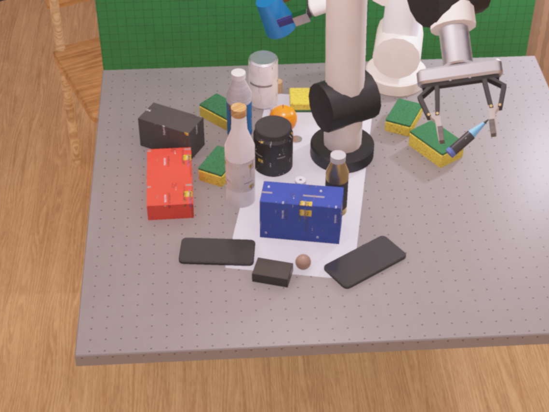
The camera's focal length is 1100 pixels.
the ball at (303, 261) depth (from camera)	2.09m
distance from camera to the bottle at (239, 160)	2.17m
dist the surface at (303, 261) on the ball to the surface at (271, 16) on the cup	0.68m
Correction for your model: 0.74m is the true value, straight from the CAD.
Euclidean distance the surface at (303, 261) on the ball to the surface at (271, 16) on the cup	0.74m
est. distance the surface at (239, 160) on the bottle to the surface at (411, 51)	0.6m
